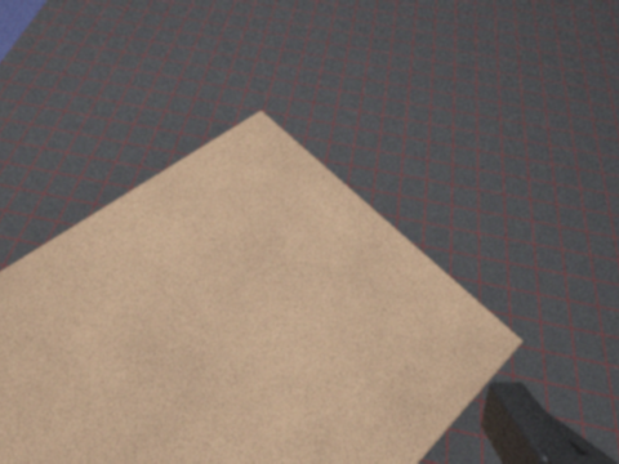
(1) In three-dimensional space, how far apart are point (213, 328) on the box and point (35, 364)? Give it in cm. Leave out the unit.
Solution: 7.9
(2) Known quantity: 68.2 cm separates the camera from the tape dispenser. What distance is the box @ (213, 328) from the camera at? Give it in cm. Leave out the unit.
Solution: 20.8
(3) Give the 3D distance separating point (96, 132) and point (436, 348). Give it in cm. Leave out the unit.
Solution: 25.9
